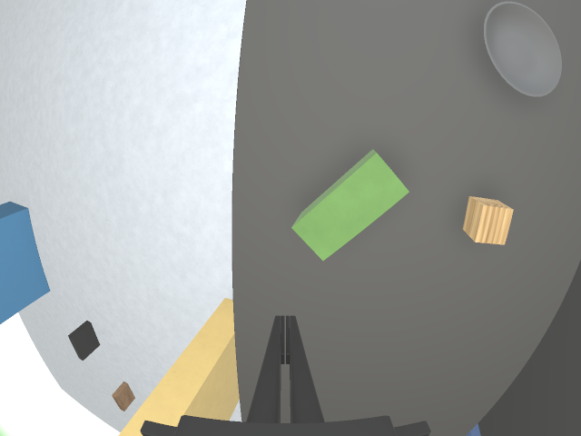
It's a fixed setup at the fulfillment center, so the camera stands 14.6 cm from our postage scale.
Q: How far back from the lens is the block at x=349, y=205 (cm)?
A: roughly 27.6 cm
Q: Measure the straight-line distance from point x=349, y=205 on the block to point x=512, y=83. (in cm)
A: roughly 25.5 cm
